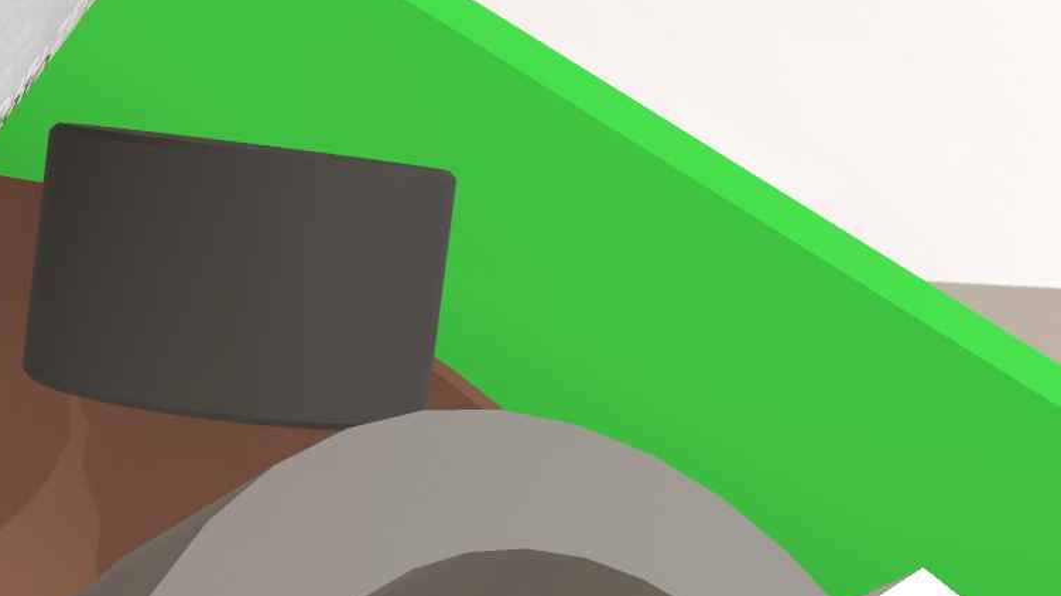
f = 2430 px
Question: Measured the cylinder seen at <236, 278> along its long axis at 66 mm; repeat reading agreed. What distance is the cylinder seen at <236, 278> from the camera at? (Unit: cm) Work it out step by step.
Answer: Real span = 6.6 cm, as given
Edge pixels: (34, 257), (440, 307)
Span in the image = sqrt((440 - 34)**2 + (307 - 257)**2) = 409 px
Depth = focal length * real span / span in the image = 2430 * 6.6 / 409 = 39.2 cm
